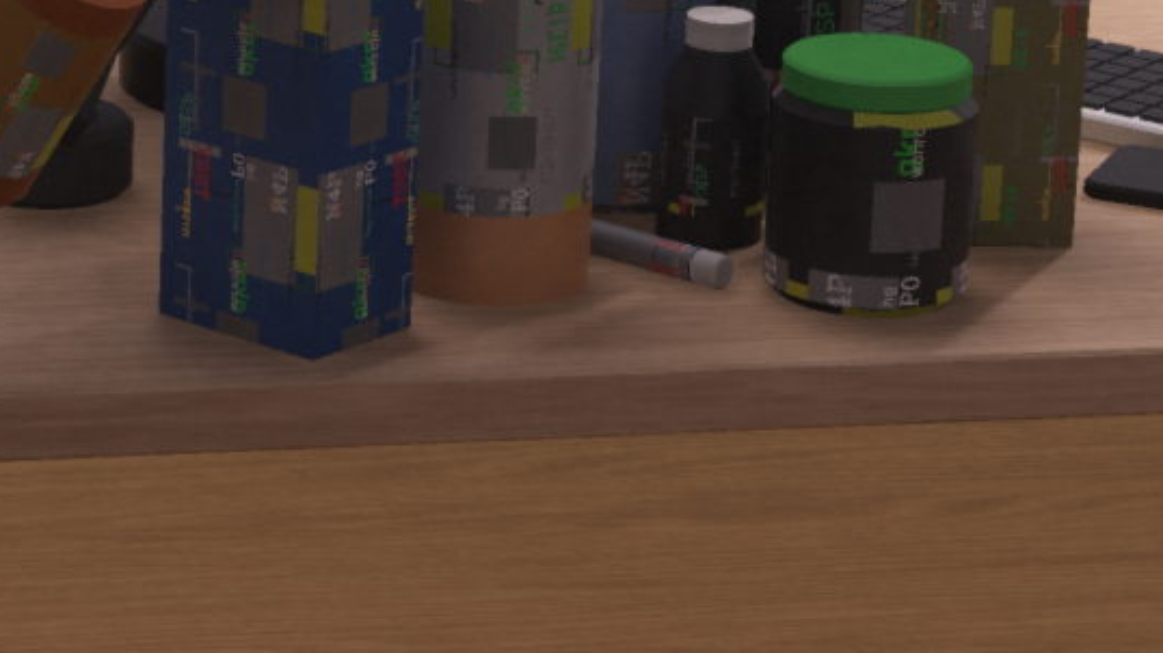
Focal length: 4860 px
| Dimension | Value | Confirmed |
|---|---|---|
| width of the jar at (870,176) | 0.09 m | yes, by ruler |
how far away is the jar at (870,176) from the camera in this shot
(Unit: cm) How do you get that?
Actual size ~ 9.0 cm (as stated)
Edge pixels: (767, 168), (972, 182)
Size in the image = sqrt((972 - 767)**2 + (182 - 168)**2) = 205 px
Distance from the camera = focal length * actual size / size in the image = 4860 * 9.0 / 205 = 213.4 cm
